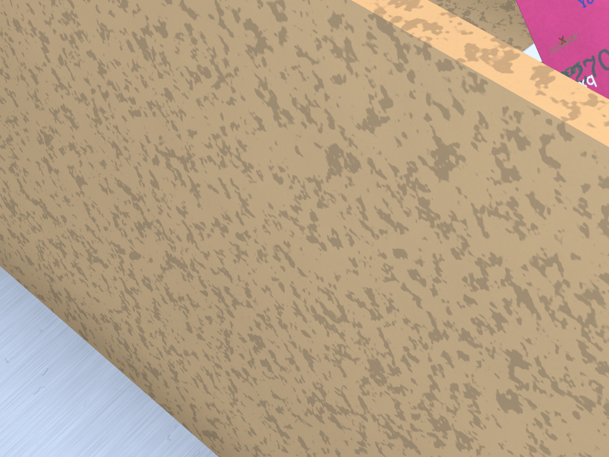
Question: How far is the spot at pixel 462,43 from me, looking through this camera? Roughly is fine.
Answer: Roughly 0.27 m

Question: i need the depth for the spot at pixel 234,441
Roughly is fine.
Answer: Roughly 0.45 m

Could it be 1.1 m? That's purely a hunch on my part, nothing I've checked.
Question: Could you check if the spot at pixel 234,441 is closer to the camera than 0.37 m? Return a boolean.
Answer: False

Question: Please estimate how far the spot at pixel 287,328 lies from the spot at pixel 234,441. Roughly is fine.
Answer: Roughly 0.09 m

